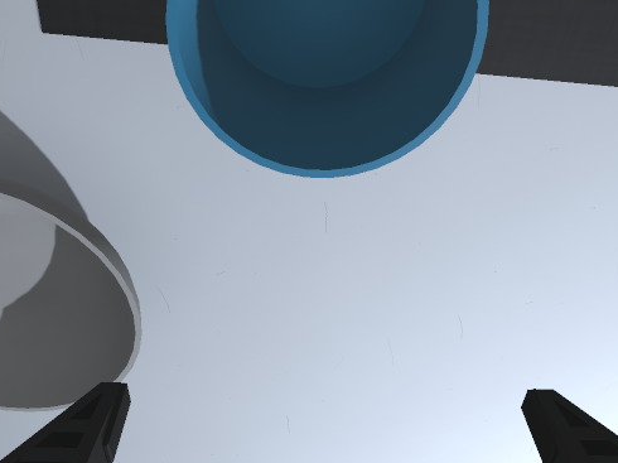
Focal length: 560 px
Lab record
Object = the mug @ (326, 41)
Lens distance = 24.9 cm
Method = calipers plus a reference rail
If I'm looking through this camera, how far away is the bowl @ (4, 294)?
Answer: 33.5 cm.
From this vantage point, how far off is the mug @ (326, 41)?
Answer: 24.9 cm.
